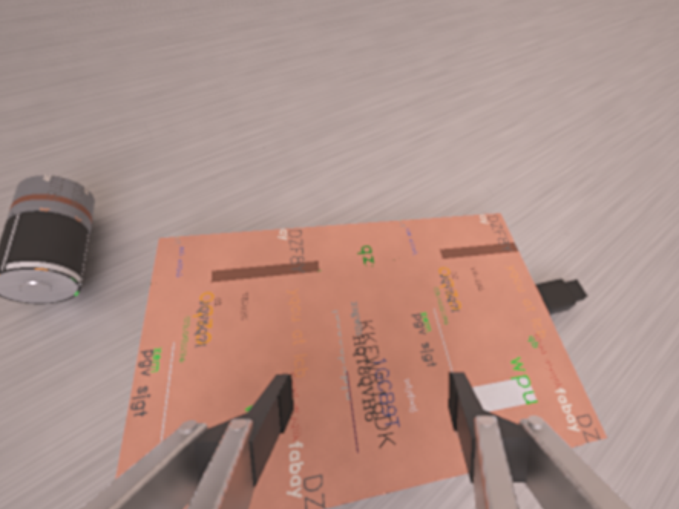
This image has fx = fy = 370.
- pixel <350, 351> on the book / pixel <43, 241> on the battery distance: 15.6 centimeters
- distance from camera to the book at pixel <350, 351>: 17.7 centimeters
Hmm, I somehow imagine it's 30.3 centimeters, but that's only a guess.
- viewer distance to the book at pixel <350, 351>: 17.7 centimeters
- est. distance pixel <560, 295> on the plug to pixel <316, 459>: 16.3 centimeters
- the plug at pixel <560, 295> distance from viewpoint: 20.5 centimeters
